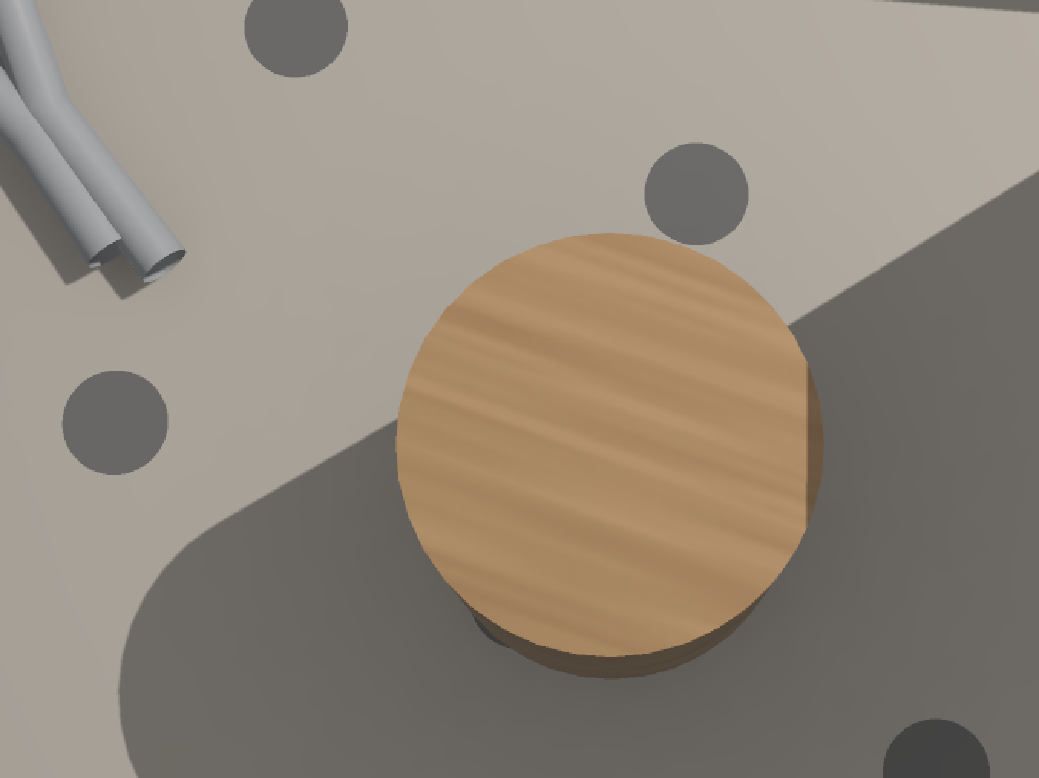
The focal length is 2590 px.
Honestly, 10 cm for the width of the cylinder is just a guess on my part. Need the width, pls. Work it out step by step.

Depth: about 27.7 cm
Edges: (461, 598), (763, 297)
Apparent size = sqrt((763 - 461)^2 + (598 - 297)^2) = 426 px
Real size = depth * apparent size / focal length = 27.7 * 426 / 2590 = 4.6 cm
